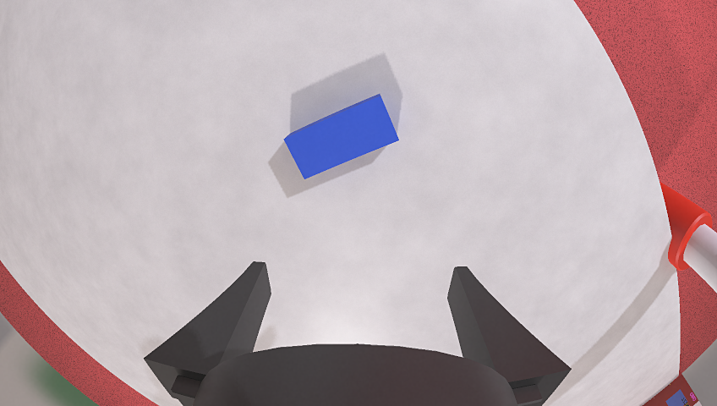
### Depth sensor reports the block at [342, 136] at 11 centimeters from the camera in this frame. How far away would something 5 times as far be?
Going by the figure you gave, it's 55 centimeters.

